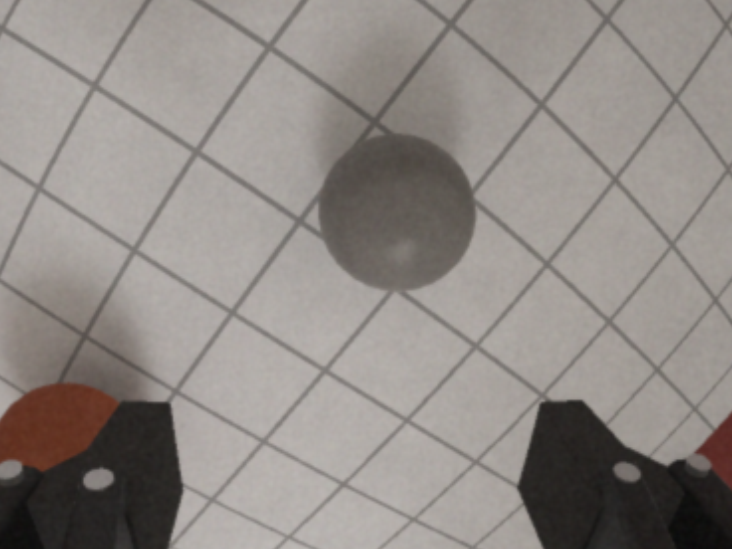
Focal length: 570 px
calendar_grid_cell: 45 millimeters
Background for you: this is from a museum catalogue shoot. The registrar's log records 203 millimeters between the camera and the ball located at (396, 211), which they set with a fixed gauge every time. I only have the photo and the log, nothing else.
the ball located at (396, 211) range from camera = 203 millimeters.
